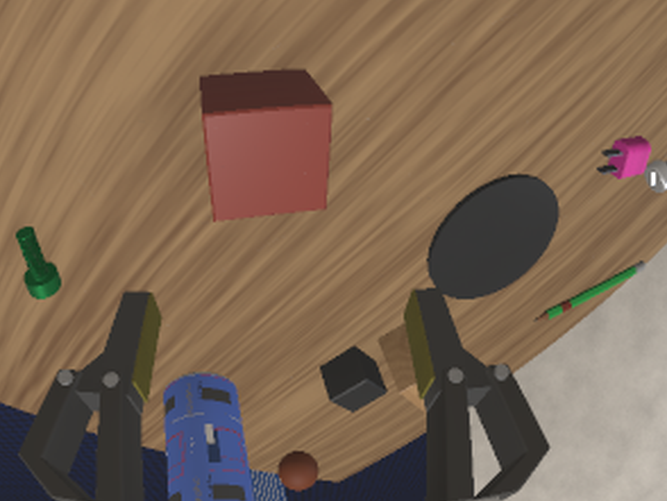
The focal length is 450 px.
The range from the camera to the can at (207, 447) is 239 millimeters.
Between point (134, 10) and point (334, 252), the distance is 160 millimeters.
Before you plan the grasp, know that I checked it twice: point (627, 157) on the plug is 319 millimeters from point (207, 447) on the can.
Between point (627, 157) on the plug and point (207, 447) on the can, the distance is 319 millimeters.
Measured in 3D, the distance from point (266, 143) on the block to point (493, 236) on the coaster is 177 millimeters.
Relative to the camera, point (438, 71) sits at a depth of 192 millimeters.
